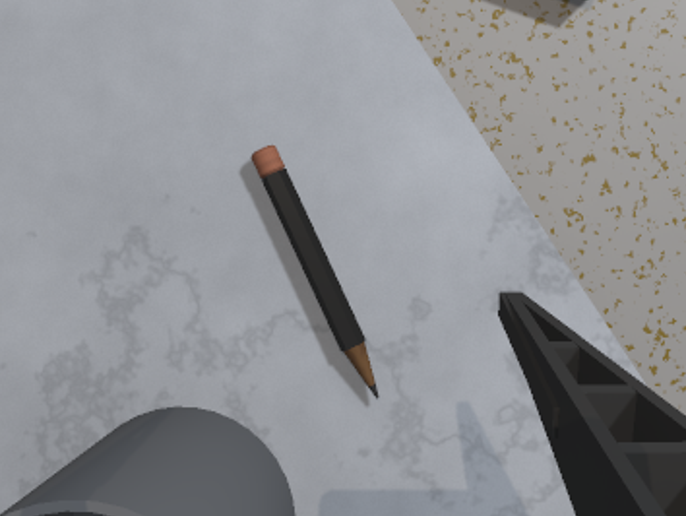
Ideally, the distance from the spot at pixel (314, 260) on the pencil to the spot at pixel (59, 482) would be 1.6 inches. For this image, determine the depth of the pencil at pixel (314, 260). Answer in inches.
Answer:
12.9 inches
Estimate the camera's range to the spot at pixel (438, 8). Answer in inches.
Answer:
13.1 inches
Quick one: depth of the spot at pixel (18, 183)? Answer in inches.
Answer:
13.5 inches
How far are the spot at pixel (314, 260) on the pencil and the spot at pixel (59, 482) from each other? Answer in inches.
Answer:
4.8 inches
